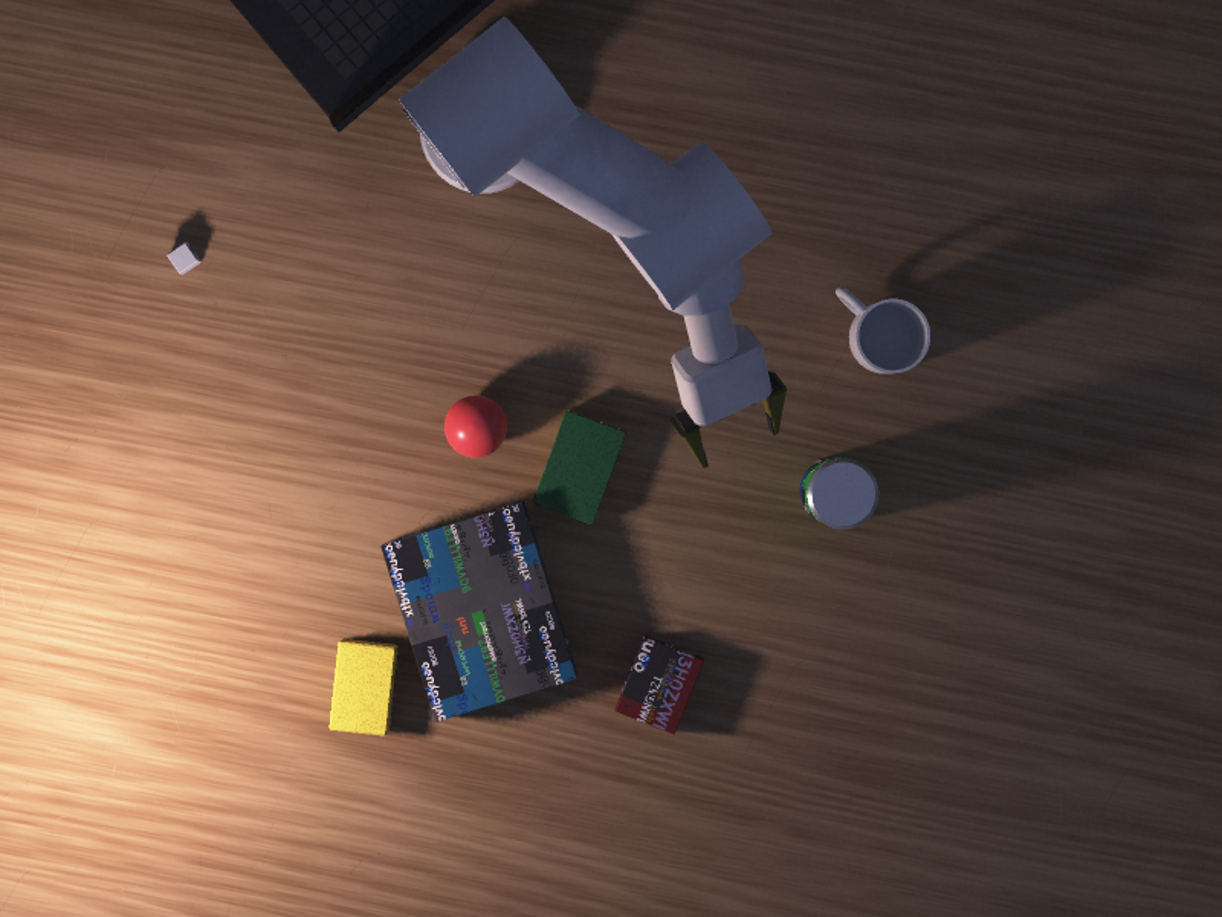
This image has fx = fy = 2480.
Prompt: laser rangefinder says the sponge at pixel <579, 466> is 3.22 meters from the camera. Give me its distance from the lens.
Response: 3.22 meters

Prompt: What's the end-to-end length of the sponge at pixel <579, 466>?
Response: about 0.13 meters

